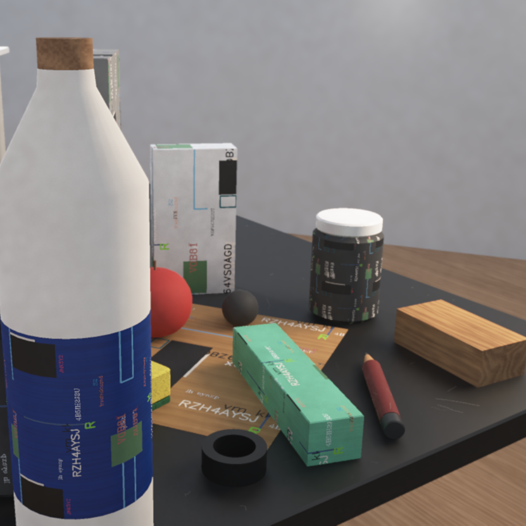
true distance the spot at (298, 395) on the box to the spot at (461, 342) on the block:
20.1 centimeters
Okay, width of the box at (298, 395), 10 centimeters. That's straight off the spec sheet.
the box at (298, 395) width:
10 centimeters
